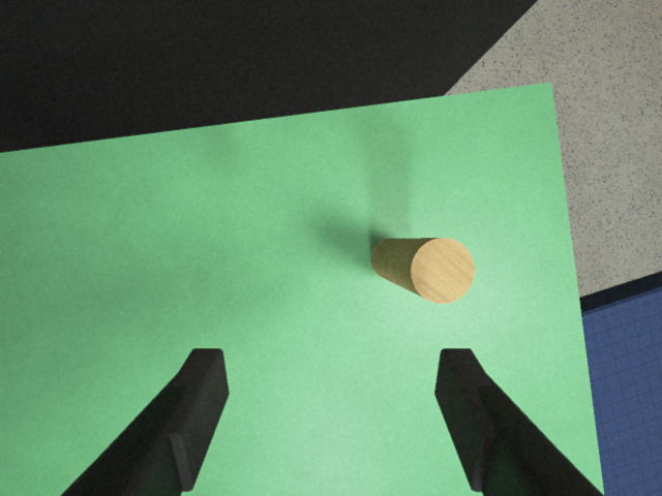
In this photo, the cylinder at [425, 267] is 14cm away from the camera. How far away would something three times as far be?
42cm
